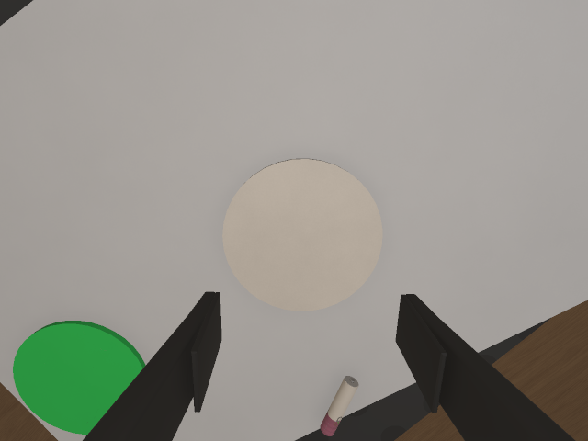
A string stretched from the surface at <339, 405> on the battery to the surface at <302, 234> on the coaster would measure 4.8 inches.
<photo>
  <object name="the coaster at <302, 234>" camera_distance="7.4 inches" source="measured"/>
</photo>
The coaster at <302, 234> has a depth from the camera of 7.4 inches.
